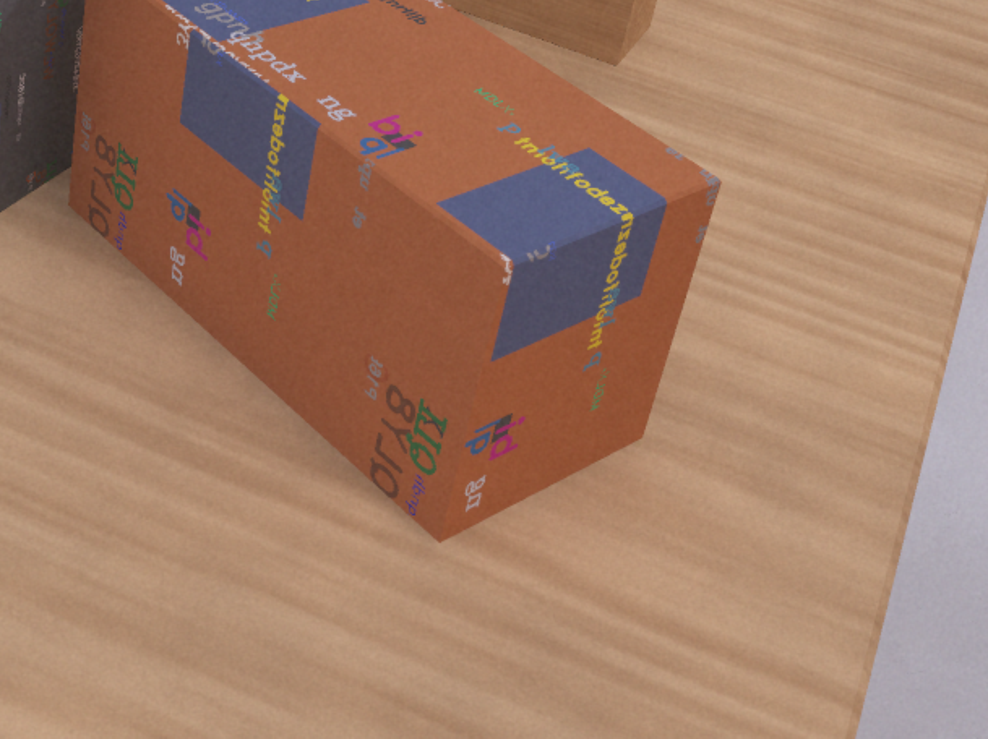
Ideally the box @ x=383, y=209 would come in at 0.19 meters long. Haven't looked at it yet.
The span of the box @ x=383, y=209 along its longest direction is 0.151 meters.
